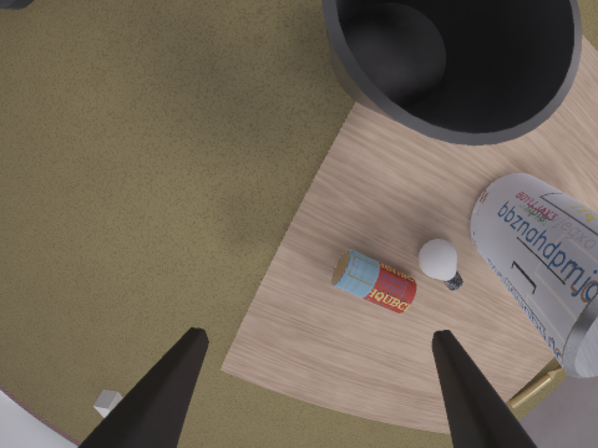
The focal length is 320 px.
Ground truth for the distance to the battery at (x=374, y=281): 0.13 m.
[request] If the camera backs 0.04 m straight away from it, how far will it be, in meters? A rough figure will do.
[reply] 0.17
